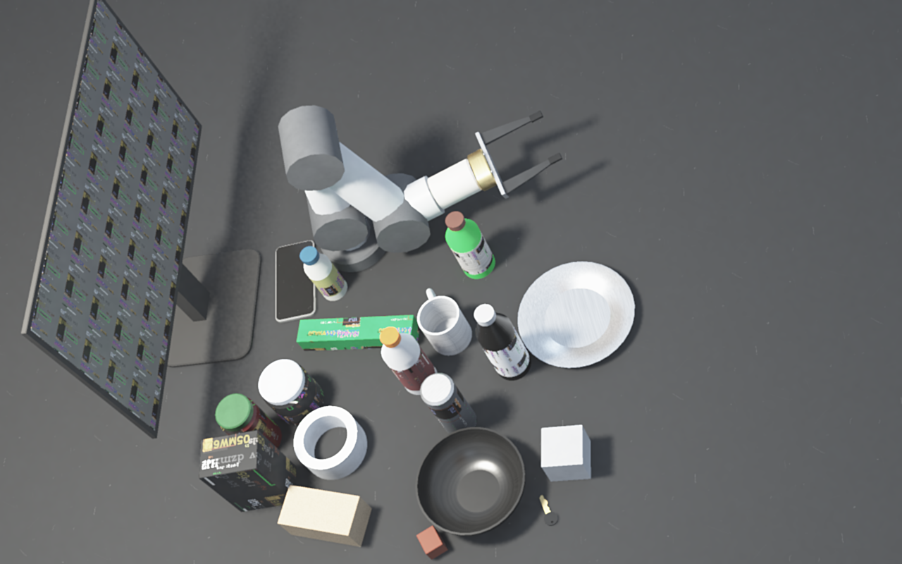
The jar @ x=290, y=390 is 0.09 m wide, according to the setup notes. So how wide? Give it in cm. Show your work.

Actual size = 9.0 cm (given)
So the width is 9.0 cm.
